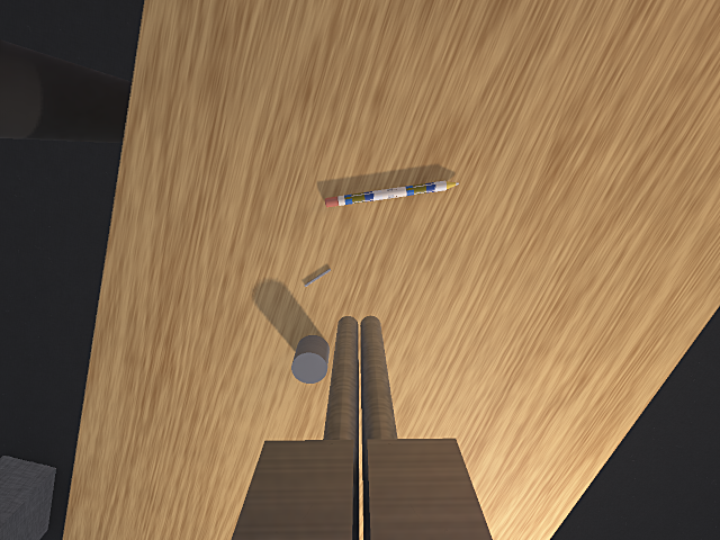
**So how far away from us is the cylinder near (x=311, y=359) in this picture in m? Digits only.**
0.34

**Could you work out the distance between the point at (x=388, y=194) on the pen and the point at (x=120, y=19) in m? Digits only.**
1

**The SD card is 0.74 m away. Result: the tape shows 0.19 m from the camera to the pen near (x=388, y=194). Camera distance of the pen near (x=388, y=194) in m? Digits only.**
0.19

